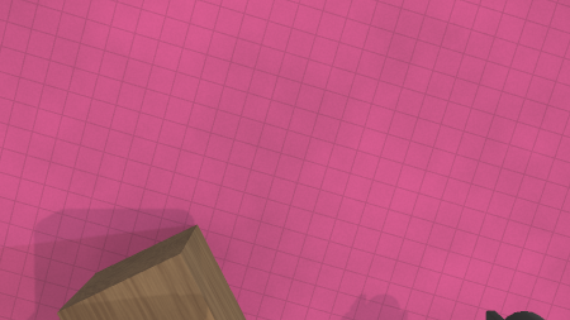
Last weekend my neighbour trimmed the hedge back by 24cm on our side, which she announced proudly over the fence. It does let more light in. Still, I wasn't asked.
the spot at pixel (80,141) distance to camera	24.1cm
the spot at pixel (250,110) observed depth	24.2cm
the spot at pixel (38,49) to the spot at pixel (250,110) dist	8.4cm
